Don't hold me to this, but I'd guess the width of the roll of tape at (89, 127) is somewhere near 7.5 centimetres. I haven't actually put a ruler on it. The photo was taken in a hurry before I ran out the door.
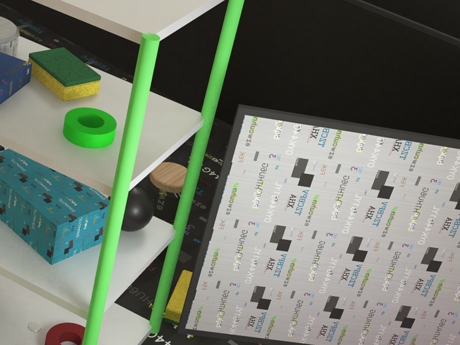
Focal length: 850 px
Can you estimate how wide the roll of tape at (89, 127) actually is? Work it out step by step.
Distance ≈ 98.0 cm
Opposite edges: (64, 123), (115, 132)
Apparent size = √((115 - 64)² + (132 - 123)²) = 52 px
True size = distance · apparent size / focal length = 98.0 · 52 / 850 = 6.0 cm
